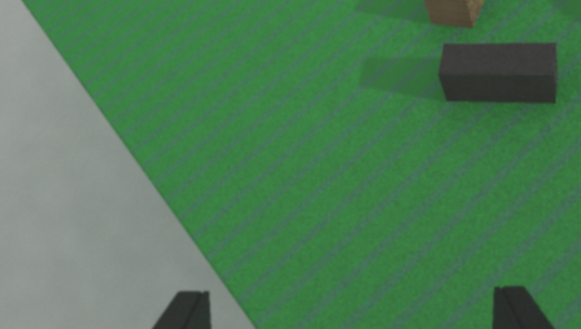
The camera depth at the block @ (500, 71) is 27.8 cm.
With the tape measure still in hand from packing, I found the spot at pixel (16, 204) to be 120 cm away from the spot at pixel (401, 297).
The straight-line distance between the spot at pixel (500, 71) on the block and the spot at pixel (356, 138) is 8.4 cm.
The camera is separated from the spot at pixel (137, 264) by 113.1 cm.
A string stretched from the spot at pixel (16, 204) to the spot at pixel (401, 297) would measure 120 cm.
